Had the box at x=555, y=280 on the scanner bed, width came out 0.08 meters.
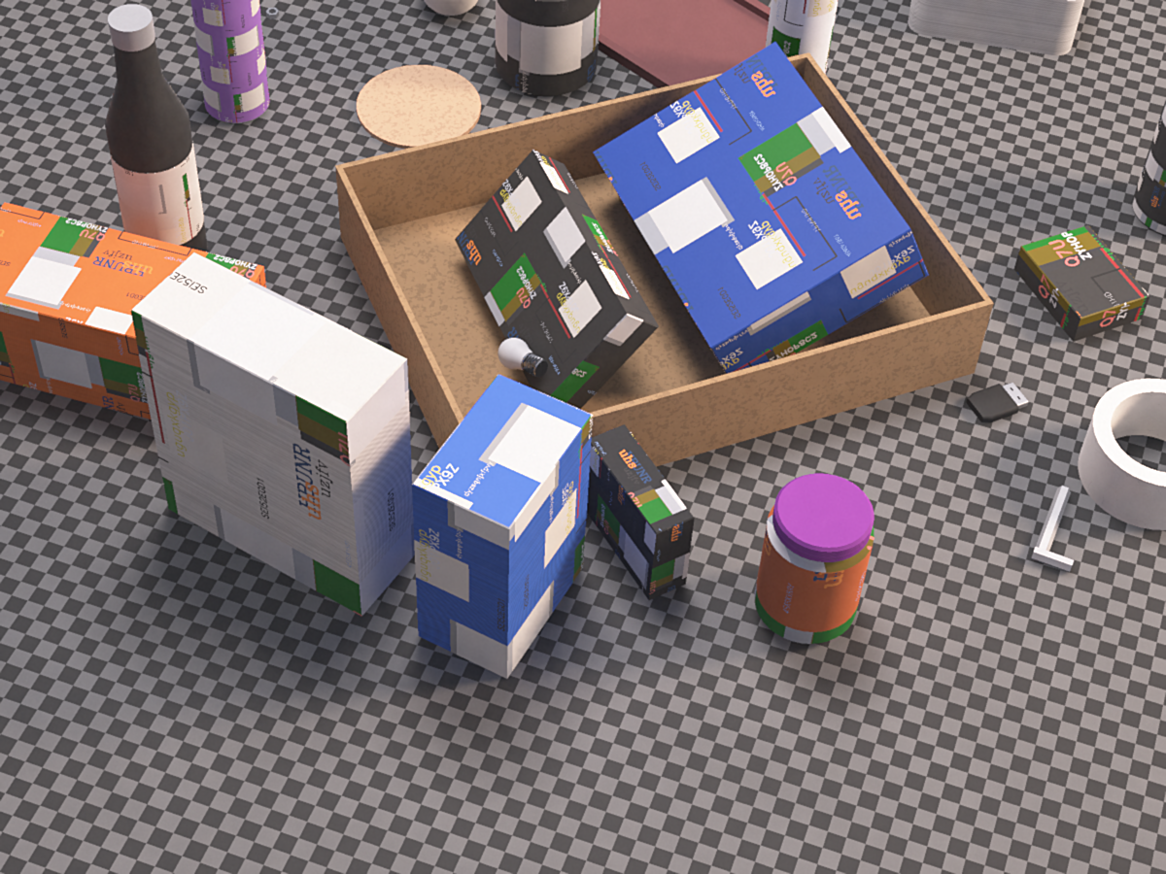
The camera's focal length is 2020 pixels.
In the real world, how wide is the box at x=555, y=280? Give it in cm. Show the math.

Real size ≈ 8.0 cm (your figure)
Answer: 8.0 cm
